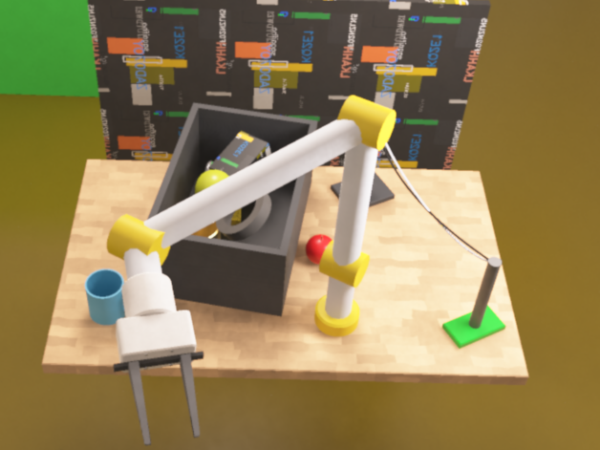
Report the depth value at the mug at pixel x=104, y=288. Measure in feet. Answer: 5.4 feet
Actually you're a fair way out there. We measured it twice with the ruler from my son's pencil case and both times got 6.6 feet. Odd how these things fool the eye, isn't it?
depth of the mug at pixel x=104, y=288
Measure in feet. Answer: 6.6 feet
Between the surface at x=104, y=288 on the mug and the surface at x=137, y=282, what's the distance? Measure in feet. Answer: 1.9 feet
